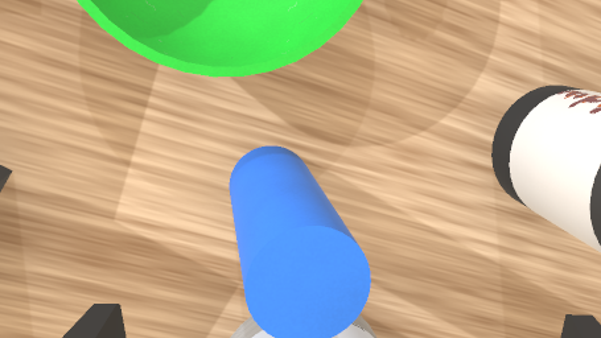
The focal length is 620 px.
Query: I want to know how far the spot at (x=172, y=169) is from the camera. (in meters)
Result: 0.222 m.
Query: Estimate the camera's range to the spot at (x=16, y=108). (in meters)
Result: 0.209 m.
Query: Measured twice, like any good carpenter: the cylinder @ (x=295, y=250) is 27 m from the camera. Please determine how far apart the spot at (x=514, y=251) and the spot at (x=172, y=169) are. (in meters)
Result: 0.14 m.
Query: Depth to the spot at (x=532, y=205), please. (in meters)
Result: 0.218 m.
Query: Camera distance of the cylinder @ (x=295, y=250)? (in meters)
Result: It looks closer to 0.143 m, so I'd double-check that 27 m.
